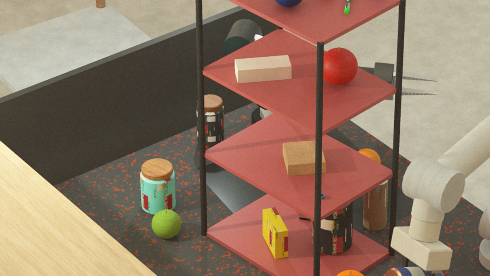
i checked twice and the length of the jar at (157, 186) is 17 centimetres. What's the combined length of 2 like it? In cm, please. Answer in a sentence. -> That would be 34 centimetres.
